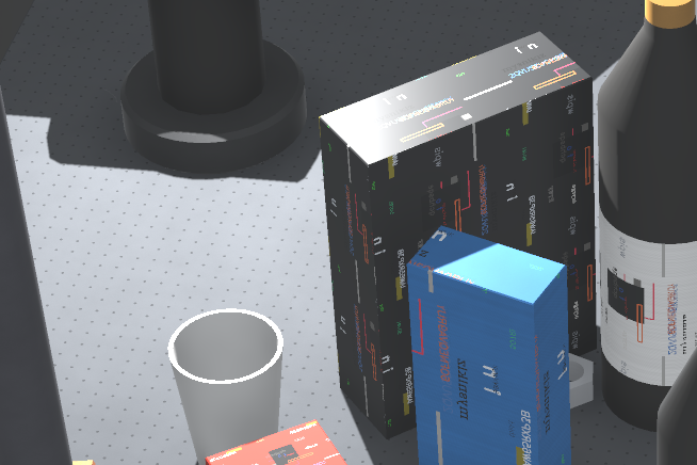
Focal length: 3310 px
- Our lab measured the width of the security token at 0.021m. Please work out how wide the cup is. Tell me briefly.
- Somewhere near 0.06m.
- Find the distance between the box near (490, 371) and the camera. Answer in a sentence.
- That's 2m.
